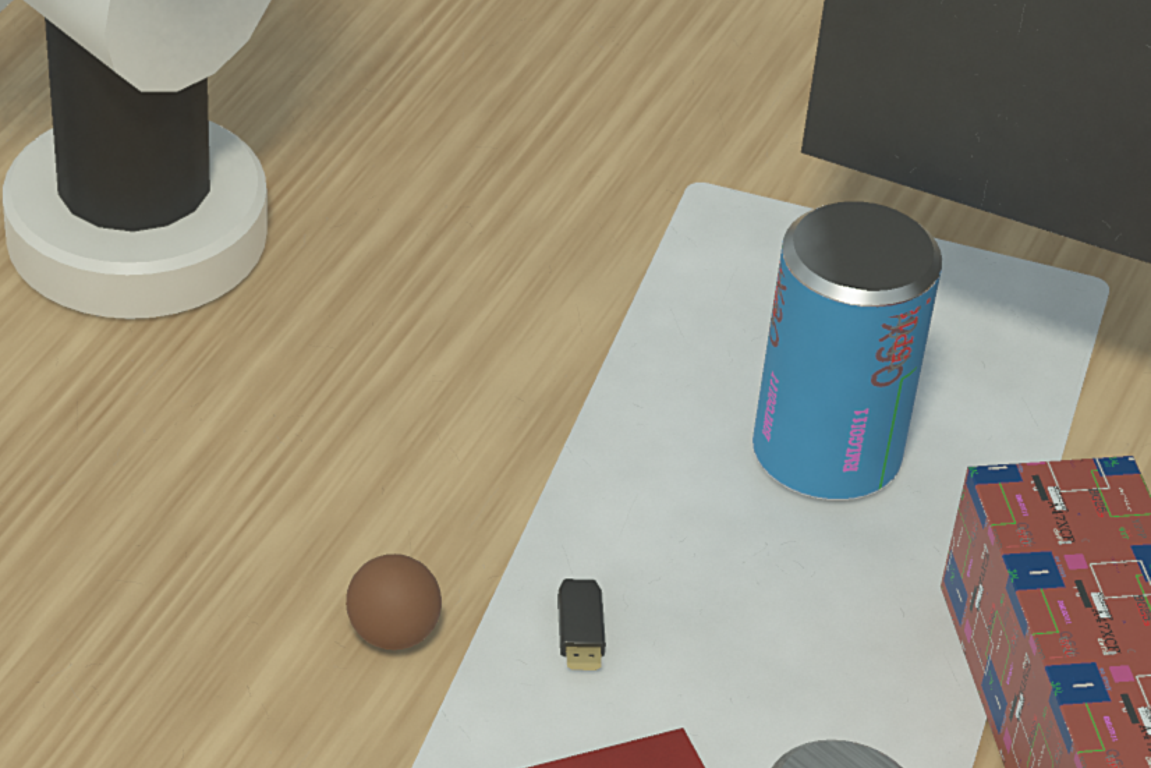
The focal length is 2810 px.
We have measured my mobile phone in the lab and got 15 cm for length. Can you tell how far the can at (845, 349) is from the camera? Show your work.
Physical span: about 13.3 cm
Edge pixels: (824, 499), (870, 202)
Apparent span = sqrt((870 - 824)^2 + (499 - 202)^2) = 301 px
Depth = focal length * physical span / apparent span = 2810 * 13.3 / 301 = 124.2 cm
